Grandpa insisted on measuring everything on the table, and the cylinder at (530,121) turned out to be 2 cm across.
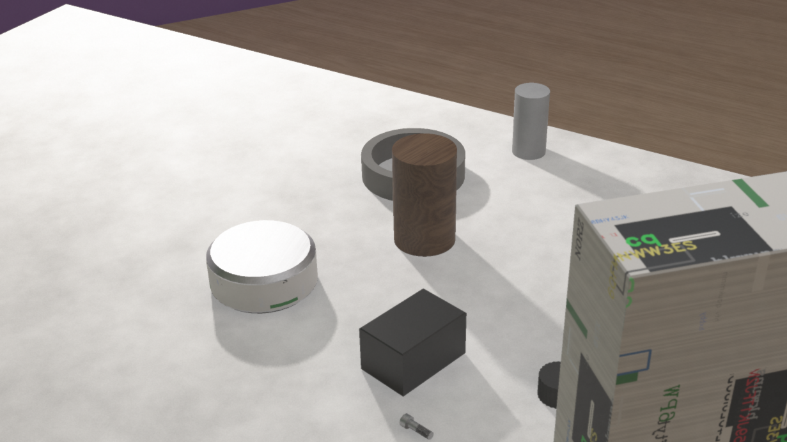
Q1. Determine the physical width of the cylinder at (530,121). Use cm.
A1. 2 cm

